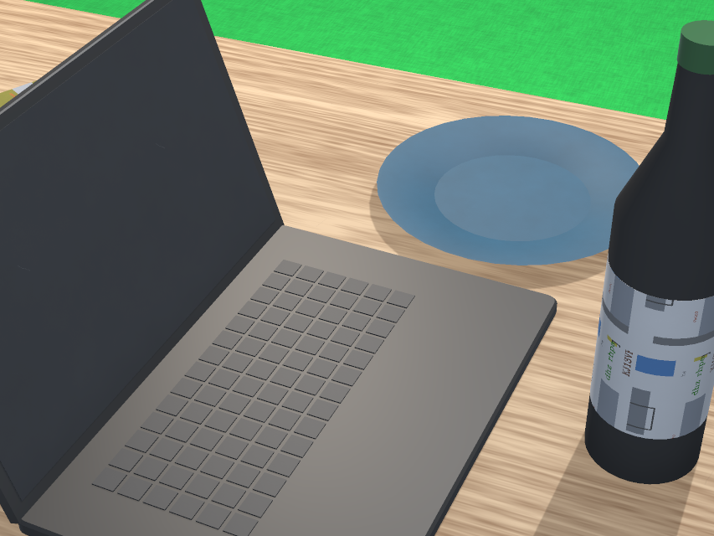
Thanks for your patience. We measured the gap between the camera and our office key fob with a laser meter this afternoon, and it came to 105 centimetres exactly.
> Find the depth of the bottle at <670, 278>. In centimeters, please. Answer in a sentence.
It's 75.4 centimeters away.
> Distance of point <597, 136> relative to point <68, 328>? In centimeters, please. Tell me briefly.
Around 53.1 centimeters, point to point.
